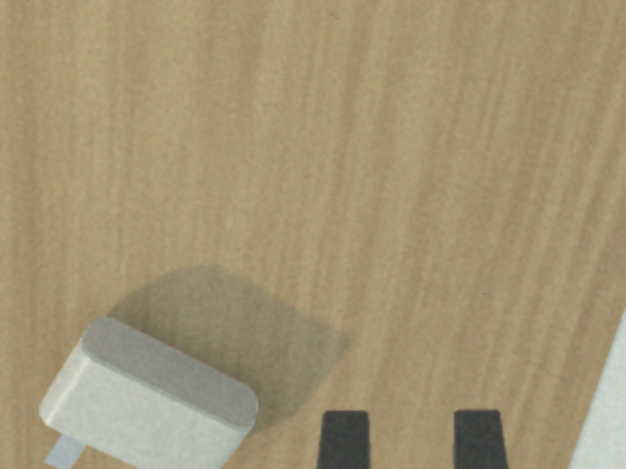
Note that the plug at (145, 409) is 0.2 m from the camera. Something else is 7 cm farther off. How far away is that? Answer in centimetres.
27
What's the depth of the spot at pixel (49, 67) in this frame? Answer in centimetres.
17.5
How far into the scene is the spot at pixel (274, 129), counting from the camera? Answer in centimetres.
17.8
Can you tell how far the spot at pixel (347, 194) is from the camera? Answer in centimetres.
18.4
